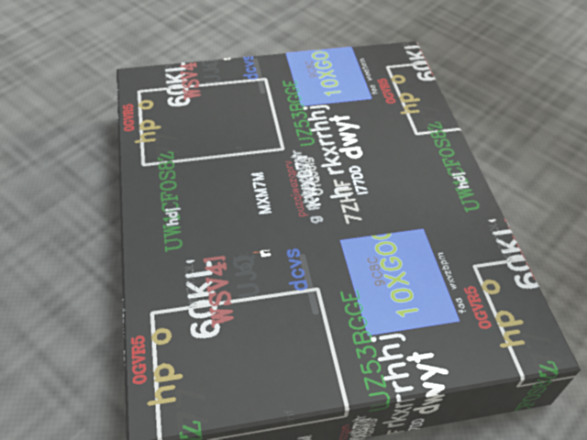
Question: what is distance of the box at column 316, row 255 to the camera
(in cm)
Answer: 18.5

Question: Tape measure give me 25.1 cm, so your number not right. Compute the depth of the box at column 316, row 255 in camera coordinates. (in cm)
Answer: 25.1

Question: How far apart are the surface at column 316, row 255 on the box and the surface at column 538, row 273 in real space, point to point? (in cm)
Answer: 10.8

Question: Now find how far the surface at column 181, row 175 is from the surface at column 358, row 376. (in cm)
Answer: 11.5

